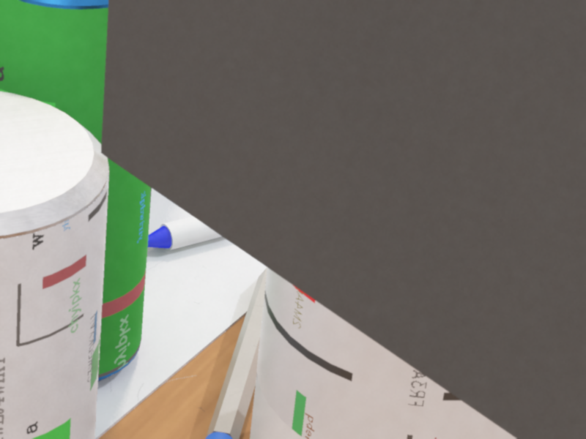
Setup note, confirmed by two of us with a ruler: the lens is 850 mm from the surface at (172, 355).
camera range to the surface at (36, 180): 666 mm
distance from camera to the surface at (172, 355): 850 mm
